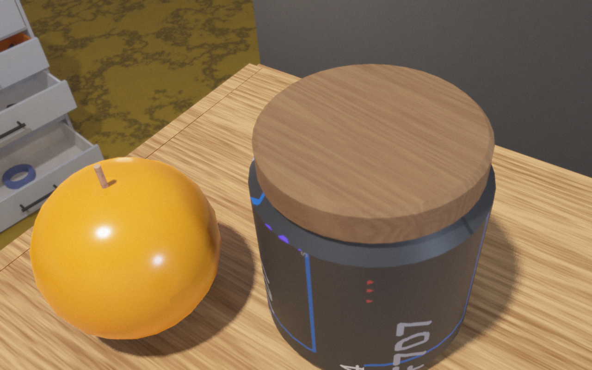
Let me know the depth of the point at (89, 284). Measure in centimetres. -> I'd say 20.1 cm.
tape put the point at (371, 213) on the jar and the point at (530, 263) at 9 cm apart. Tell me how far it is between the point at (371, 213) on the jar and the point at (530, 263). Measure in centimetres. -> 9 cm
